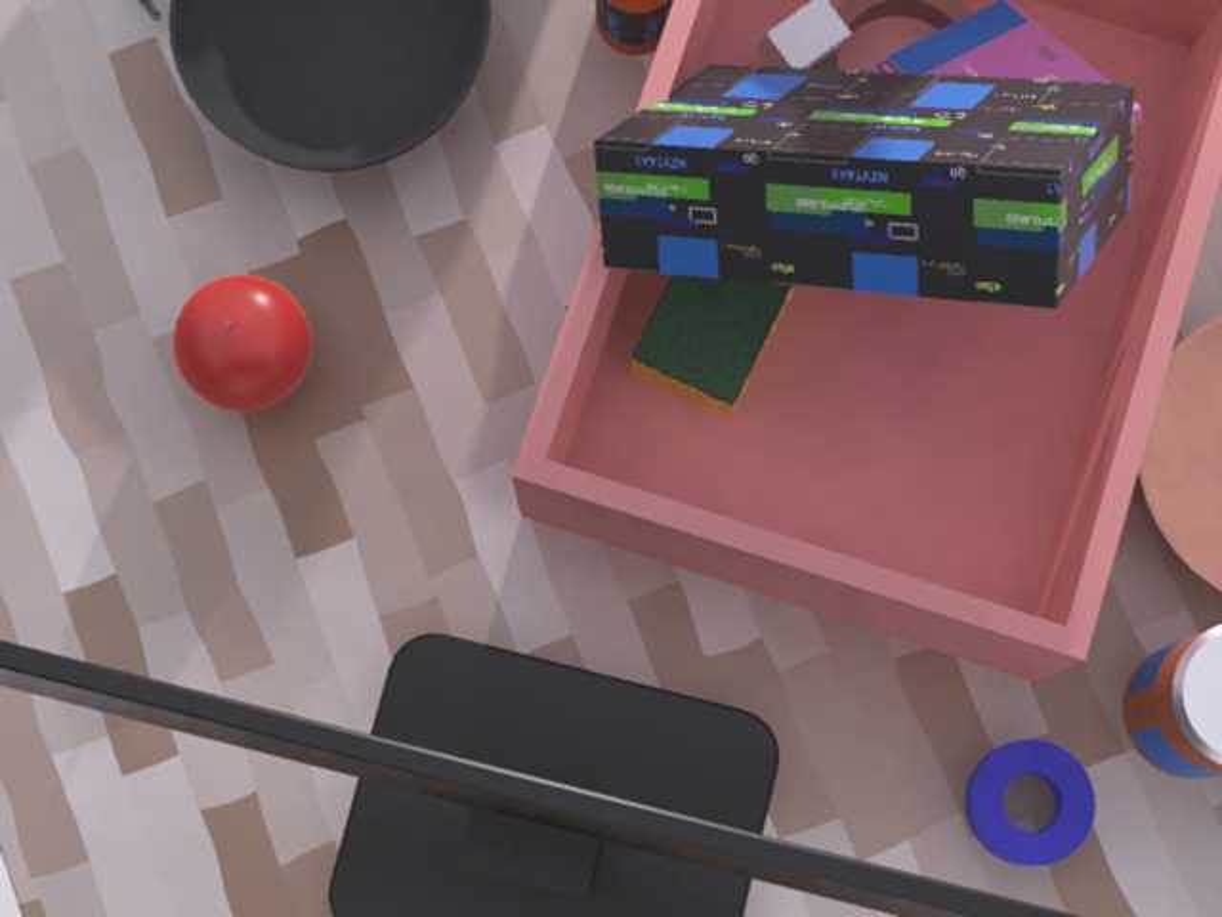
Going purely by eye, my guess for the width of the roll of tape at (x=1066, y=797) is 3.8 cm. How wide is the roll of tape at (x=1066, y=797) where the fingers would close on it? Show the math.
Distance ≈ 109.7 cm
Opposite edges: (965, 802), (1095, 802)
Apparent size = 1095 - 965 = 130 px
Focal length ≈ 2040 px
Real size = distance × apparent size / focal length = 109.7 × 130 / 2040 = 7.0 cm
